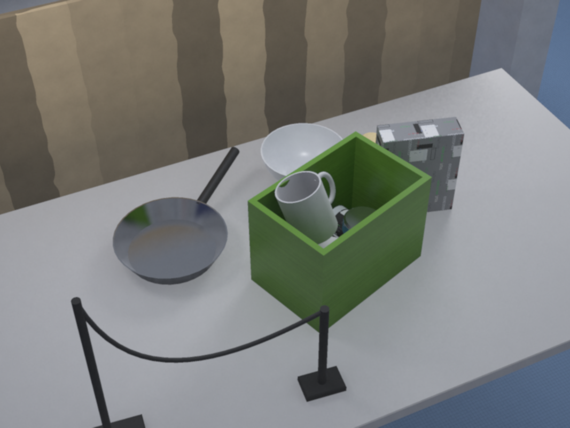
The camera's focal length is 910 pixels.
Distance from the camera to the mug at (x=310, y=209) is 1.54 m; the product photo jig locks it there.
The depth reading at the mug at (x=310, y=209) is 1.54 m.
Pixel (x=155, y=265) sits 1.71 m from the camera.
